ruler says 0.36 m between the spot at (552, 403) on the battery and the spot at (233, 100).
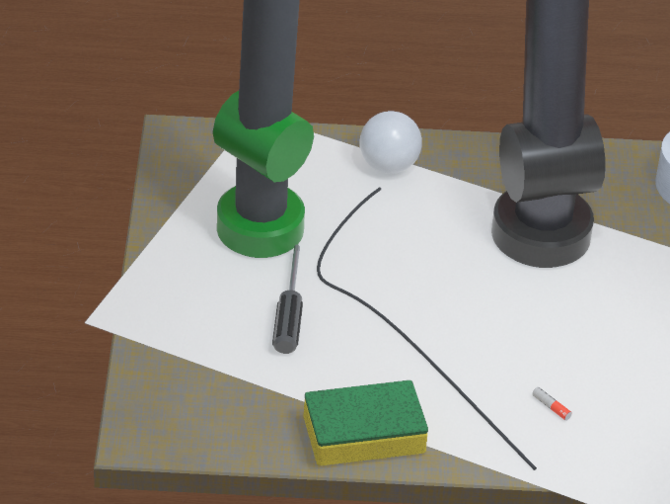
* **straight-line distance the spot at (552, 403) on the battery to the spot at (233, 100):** 0.36 m
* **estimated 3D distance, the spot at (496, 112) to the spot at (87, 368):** 0.73 m
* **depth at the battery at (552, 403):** 1.79 m
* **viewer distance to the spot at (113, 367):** 1.81 m
